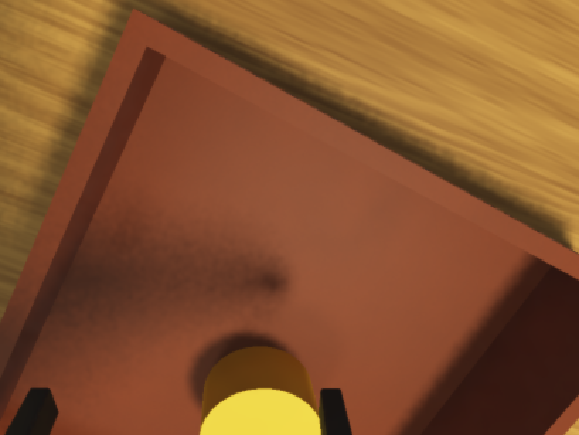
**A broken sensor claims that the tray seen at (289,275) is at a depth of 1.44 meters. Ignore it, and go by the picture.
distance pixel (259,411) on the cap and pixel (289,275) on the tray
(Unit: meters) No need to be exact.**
0.05 meters

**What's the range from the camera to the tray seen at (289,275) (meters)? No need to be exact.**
0.17 meters

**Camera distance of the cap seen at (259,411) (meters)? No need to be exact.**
0.16 meters

